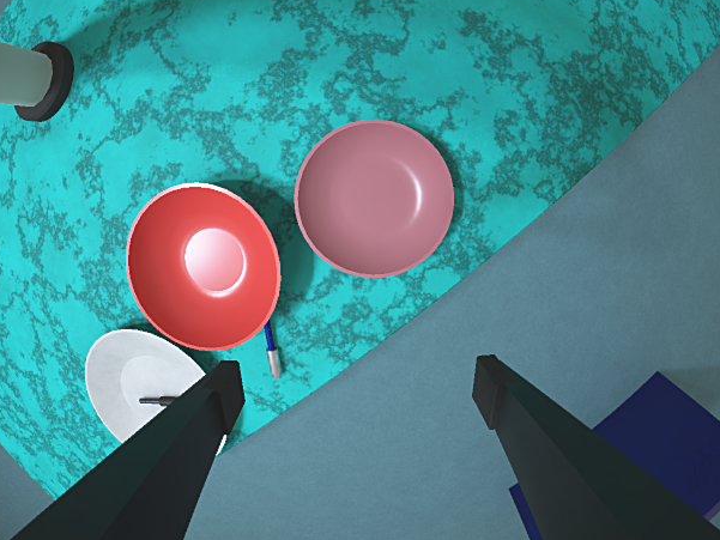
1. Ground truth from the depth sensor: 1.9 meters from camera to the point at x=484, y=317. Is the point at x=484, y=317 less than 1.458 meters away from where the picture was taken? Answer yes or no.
No
